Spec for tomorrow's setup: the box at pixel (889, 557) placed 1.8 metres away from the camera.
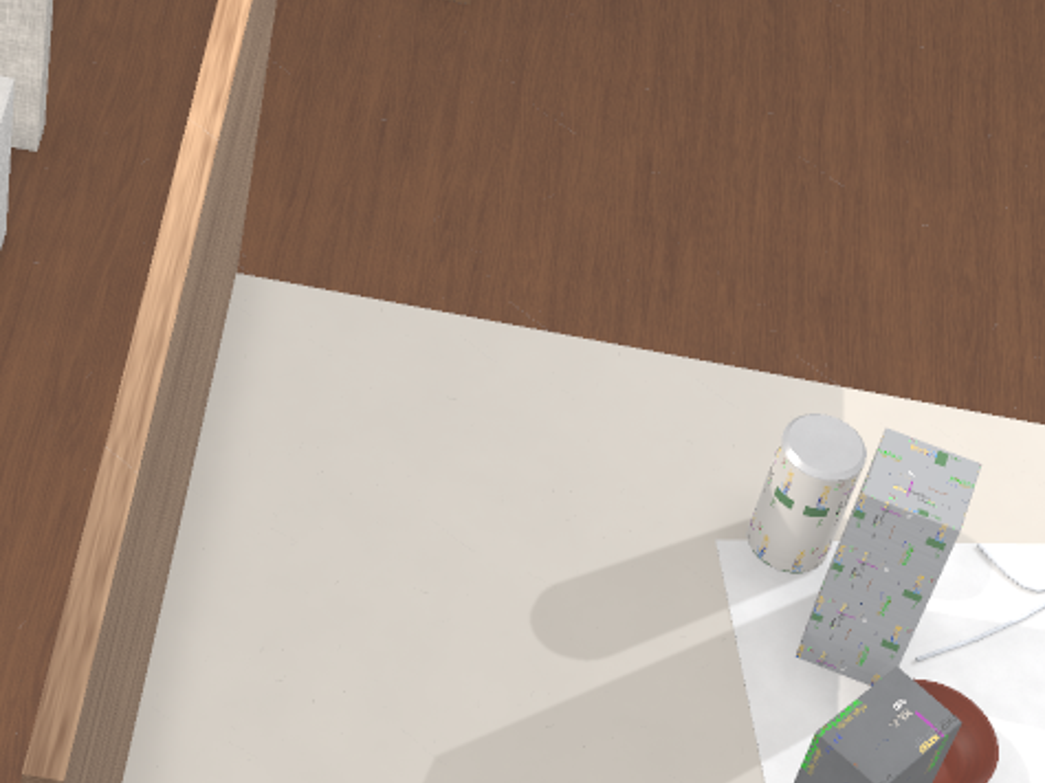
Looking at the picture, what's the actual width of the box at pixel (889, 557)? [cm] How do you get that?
Depth: about 205.1 cm
Endpoints: (841, 541), (937, 580)
Size in pixels = sqrt((937 - 841)^2 + (580 - 541)^2) = 104 px
Focal length: about 2830 px
Actual size = depth * size in pixels / focal length = 205.1 * 104 / 2830 = 7.5 cm
